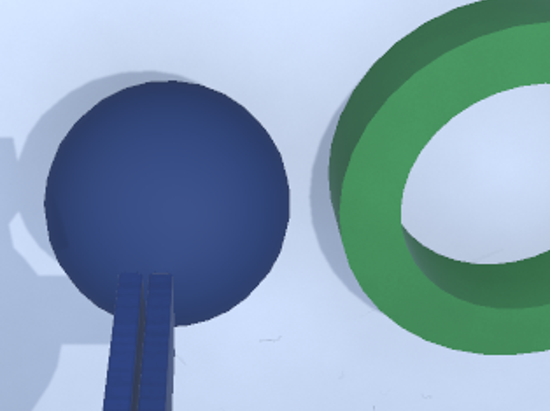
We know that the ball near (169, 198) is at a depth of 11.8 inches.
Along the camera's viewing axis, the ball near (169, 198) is 11.8 inches out.
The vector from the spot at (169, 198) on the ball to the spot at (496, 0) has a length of 6.2 inches.
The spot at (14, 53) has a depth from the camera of 14.1 inches.
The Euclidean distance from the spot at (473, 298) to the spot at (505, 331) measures 0.8 inches.
